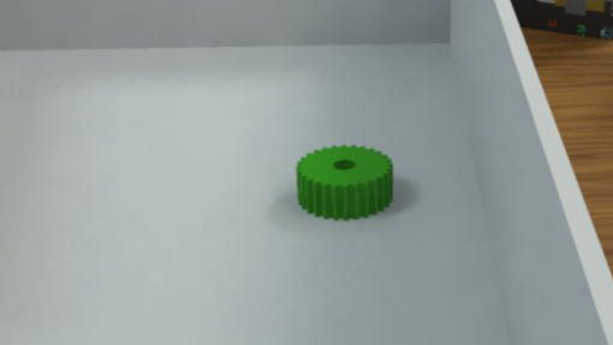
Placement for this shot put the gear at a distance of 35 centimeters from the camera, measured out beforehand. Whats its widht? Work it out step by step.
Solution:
Distance from the camera = 35.0 cm (as stated)
Opposite edges: (297, 183), (392, 183)
Apparent span = 392 - 297 = 95 px
Focal length: about 1140 px
True span = distance from the camera * apparent span / focal length = 35.0 * 95 / 1140 = 2.9 cm
